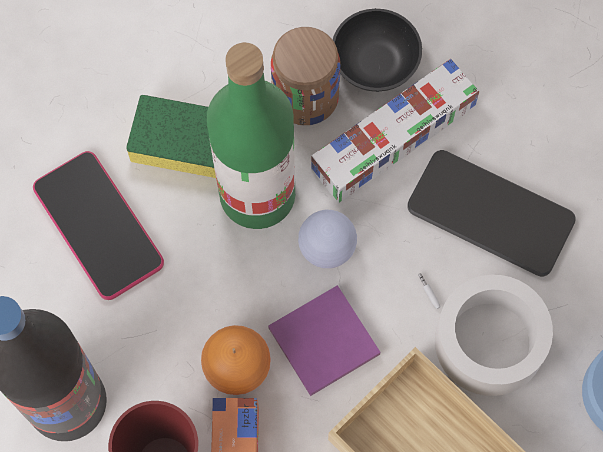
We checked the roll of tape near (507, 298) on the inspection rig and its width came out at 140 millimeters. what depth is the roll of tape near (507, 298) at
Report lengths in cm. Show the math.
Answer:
Physical size = 14.0 cm (your figure)
Opposite edges: (443, 305), (541, 364)
Apparent size = √((541 - 443)² + (364 - 305)²) = 114 px
Focal length ≈ 1410 px
Depth = focal length · physical size / apparent size = 1410 · 14.0 / 114 = 173.2 cm
